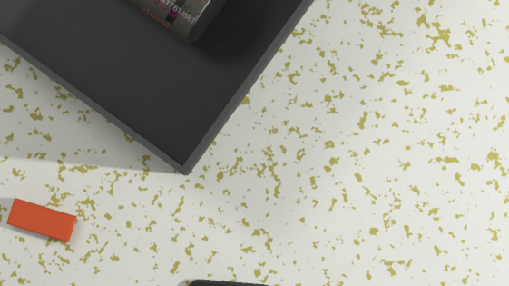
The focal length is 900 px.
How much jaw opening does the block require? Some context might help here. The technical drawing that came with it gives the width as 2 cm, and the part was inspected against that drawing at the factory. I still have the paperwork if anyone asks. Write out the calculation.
True size = 2.0 cm (from the question)
Answer: 2.0 cm
